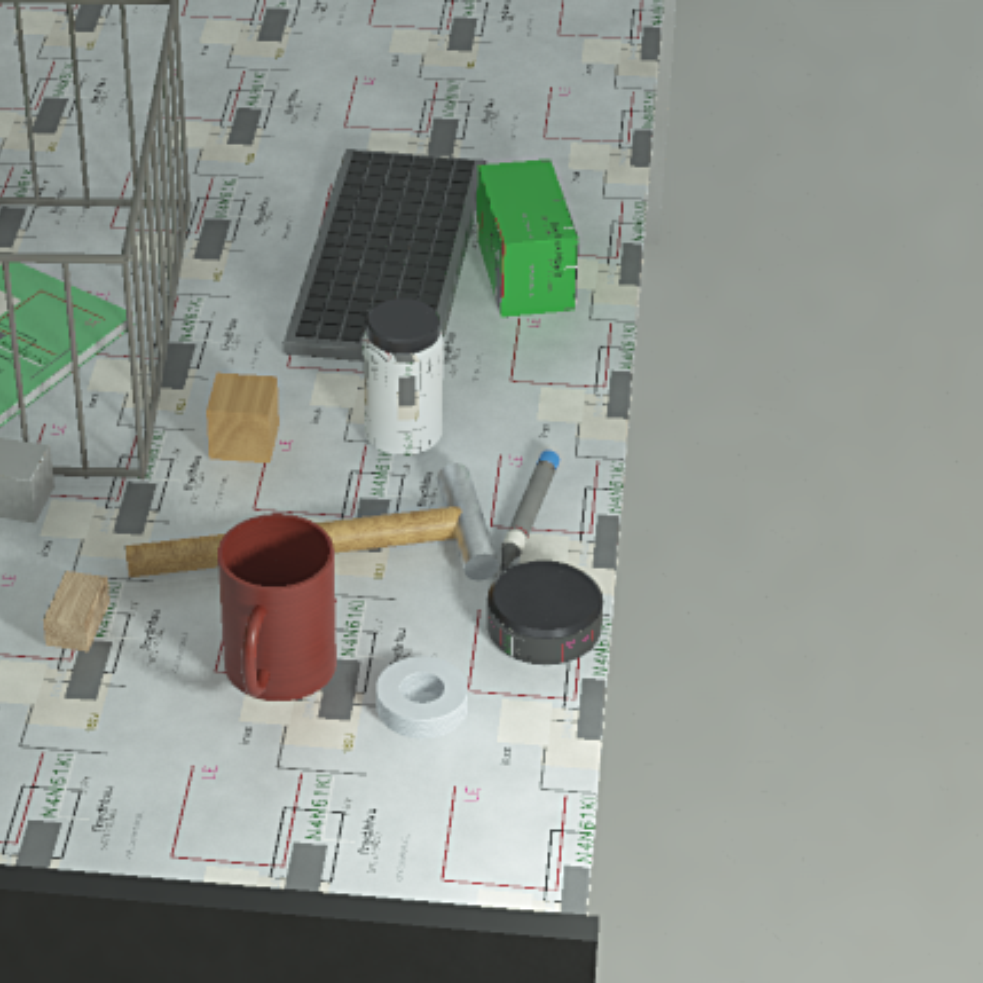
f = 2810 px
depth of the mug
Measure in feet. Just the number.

6.5

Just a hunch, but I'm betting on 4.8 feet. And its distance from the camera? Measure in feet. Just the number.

6.5

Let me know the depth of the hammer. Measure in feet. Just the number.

7

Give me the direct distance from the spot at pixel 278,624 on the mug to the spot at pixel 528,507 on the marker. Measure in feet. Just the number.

0.9

